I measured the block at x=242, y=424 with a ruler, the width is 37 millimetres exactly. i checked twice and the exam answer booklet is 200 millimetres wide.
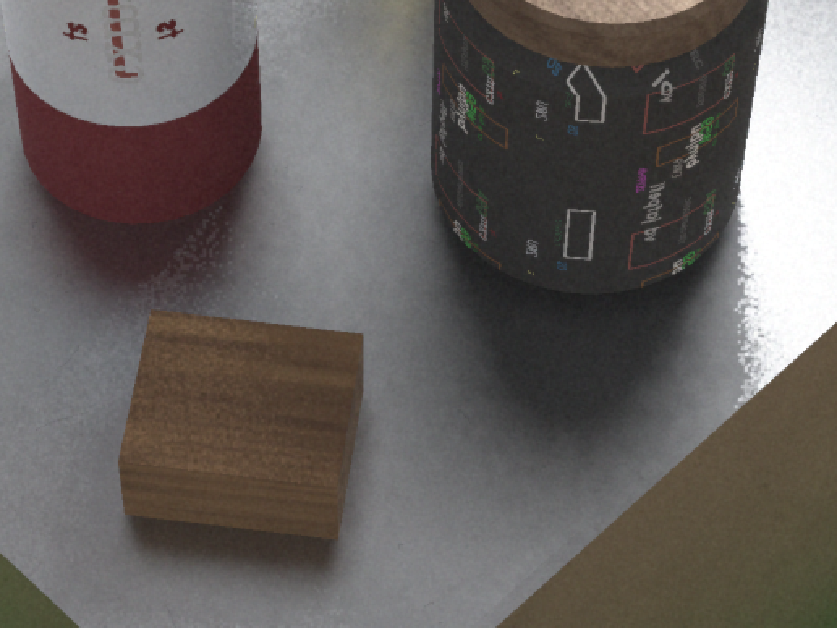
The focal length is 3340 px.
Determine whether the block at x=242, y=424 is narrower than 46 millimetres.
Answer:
yes
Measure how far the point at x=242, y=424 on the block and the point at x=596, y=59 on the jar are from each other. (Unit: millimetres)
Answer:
84 millimetres
